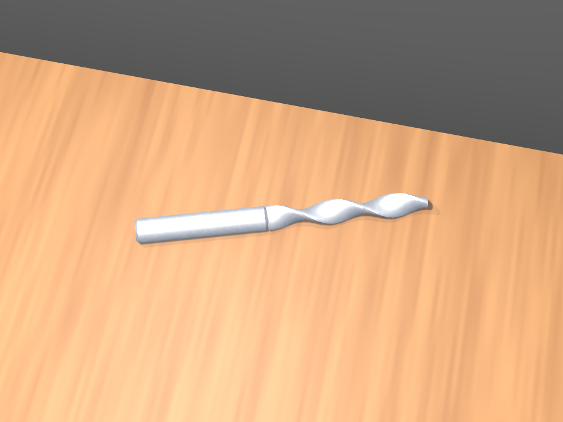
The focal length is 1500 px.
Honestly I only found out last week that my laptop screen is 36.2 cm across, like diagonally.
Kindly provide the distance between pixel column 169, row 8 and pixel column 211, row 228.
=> ~6.3 cm
